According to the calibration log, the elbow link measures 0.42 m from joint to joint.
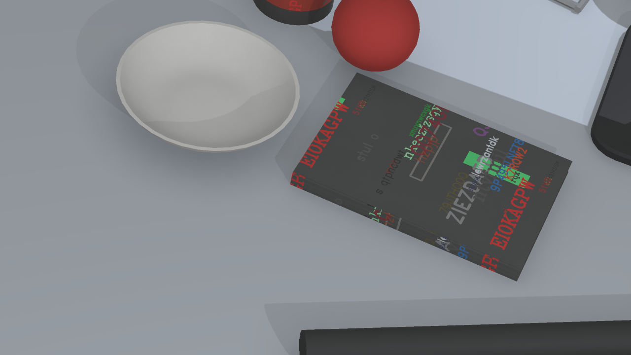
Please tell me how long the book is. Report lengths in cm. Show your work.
Depth ≈ 123.2 cm
Edges: (322, 126), (544, 221)
Size in pixels = √((544 − 322)² + (221 − 126)²) = 241 px
Focal length ≈ 1680 px
True size = depth × size in pixels ÷ focal length = 123.2 × 241 ÷ 1680 = 17.7 cm
